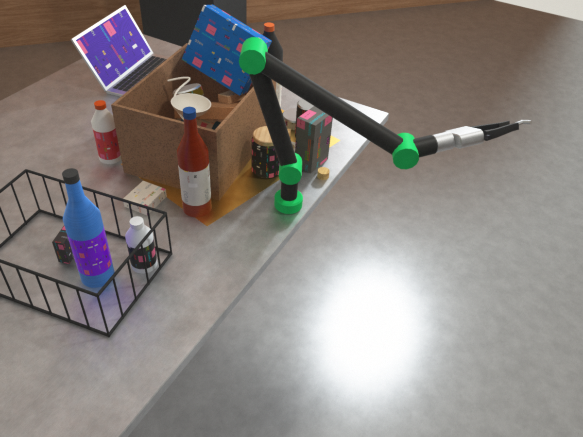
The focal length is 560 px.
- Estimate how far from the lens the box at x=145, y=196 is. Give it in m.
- 1.469 m
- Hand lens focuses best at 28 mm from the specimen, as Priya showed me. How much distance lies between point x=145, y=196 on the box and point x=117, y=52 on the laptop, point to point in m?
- 0.746 m
